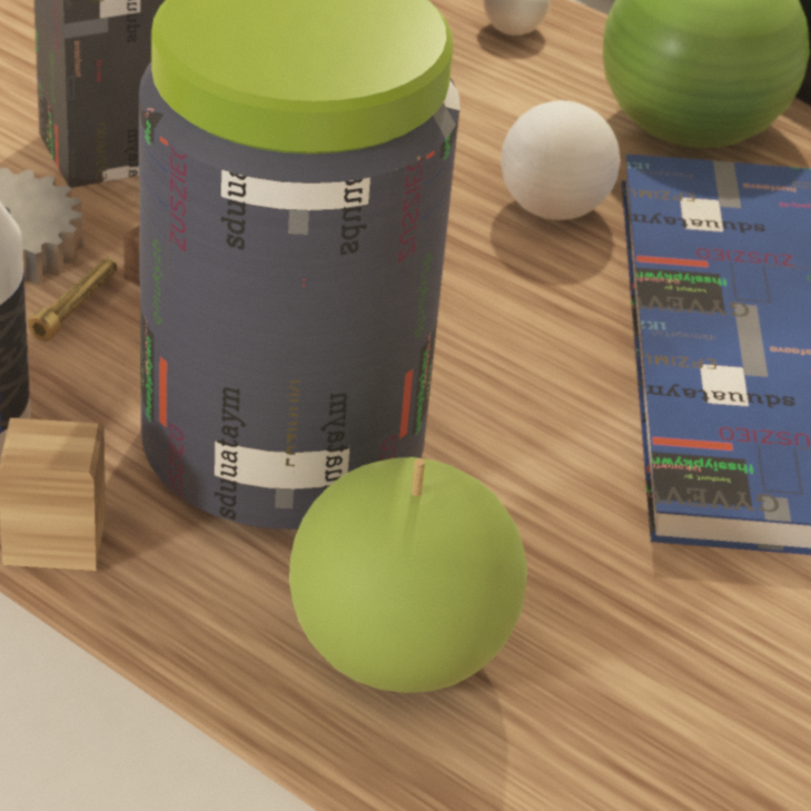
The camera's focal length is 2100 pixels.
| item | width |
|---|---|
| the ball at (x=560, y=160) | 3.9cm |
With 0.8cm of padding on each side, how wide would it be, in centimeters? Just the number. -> 5.5
